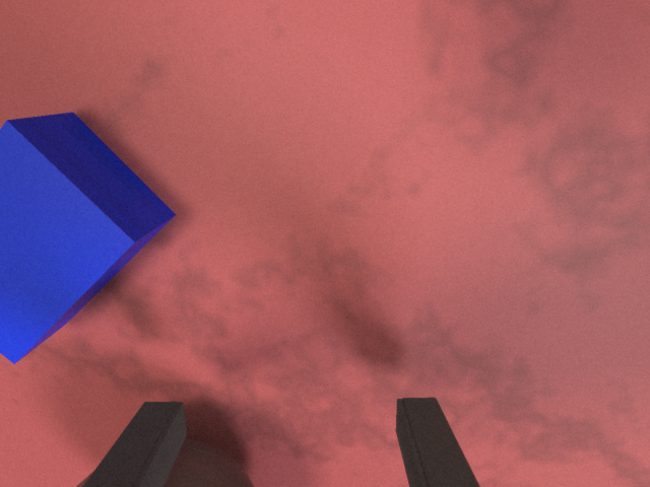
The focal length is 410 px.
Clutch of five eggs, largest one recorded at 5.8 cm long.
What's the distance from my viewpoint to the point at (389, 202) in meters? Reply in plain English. I'd estimate 0.108 metres.
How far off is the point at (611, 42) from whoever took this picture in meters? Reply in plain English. Roughly 0.088 metres.
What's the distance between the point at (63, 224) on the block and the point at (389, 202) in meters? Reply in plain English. My estimate is 0.082 metres.
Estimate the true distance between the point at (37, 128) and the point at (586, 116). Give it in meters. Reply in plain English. Looks like 0.129 metres.
